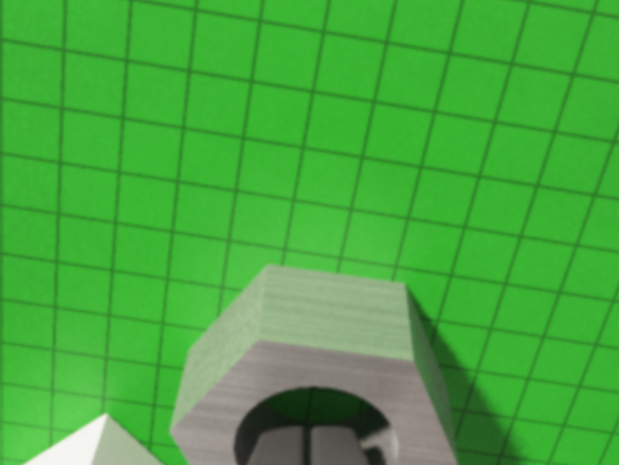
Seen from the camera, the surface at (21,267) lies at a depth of 148 mm.
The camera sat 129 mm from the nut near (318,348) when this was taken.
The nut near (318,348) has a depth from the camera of 129 mm.
